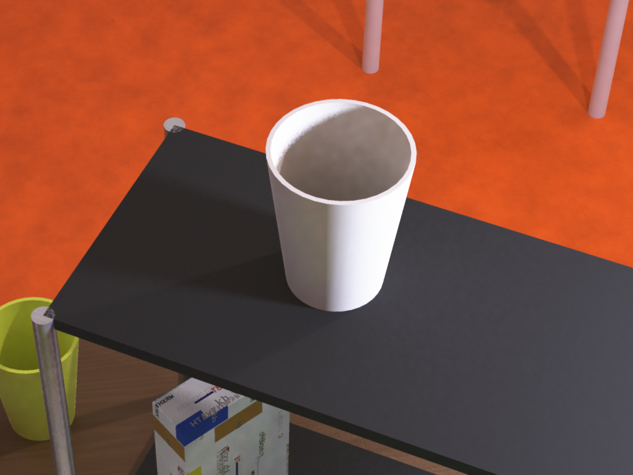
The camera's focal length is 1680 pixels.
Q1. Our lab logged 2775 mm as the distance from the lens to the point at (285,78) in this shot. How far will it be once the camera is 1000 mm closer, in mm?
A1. 1775 mm.

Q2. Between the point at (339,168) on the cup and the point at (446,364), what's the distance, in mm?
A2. 138 mm.

